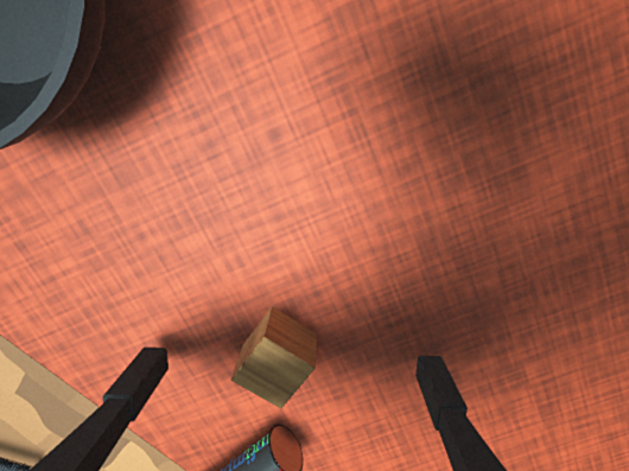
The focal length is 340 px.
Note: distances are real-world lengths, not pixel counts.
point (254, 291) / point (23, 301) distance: 3.6 inches.
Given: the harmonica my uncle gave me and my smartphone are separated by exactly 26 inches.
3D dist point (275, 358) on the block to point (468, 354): 3.2 inches.
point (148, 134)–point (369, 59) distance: 3.1 inches.
